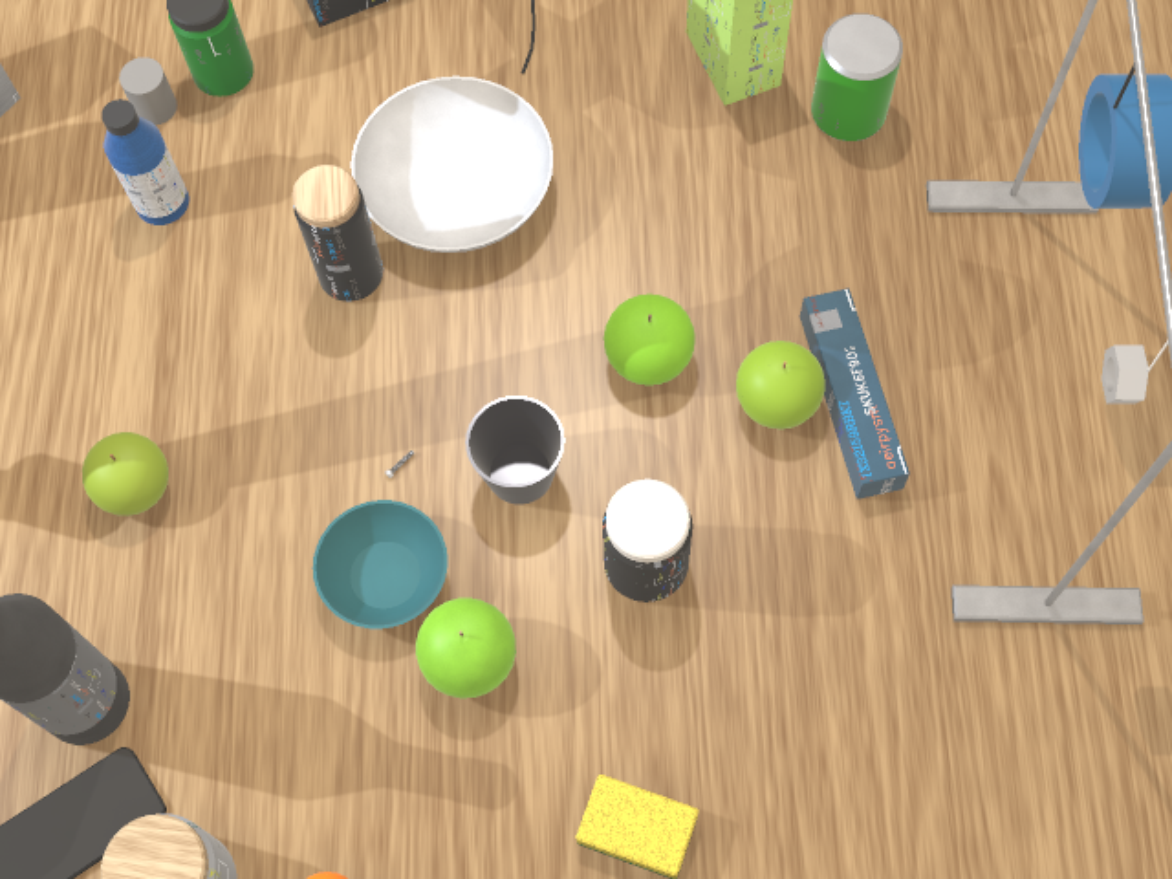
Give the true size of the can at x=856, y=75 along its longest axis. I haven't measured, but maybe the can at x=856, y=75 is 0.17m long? 0.12m
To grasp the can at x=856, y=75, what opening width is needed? 0.07m
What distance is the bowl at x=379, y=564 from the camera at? 1.45m
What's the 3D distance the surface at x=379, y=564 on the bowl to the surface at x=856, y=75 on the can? 0.62m
